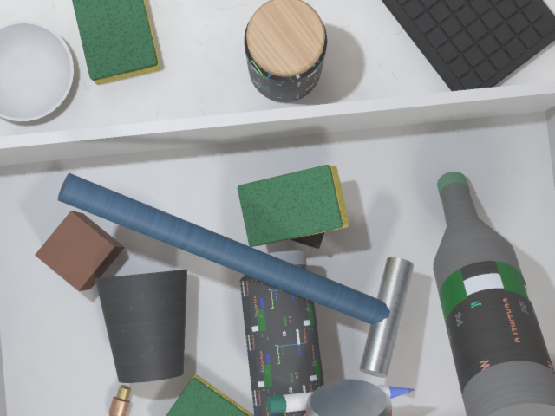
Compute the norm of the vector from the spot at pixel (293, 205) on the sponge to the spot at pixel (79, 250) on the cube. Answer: Roughly 21 centimeters
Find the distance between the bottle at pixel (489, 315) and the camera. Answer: Roughly 75 centimeters
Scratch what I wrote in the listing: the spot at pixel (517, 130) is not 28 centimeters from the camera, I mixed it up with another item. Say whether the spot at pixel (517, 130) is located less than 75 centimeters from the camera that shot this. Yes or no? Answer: No
